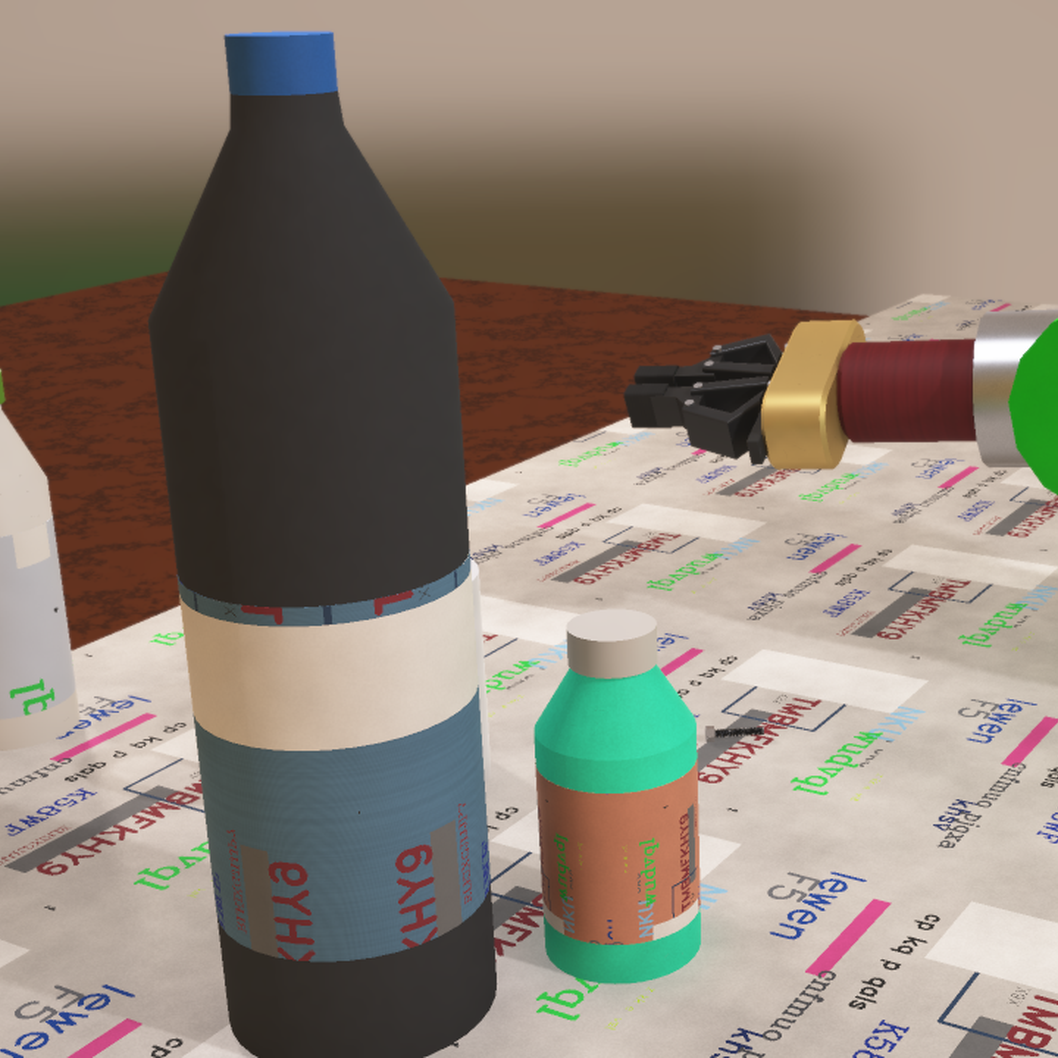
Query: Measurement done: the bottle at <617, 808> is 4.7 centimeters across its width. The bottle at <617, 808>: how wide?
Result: 4.7 centimeters
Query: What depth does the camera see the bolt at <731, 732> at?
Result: Depth: 70.4 centimeters.
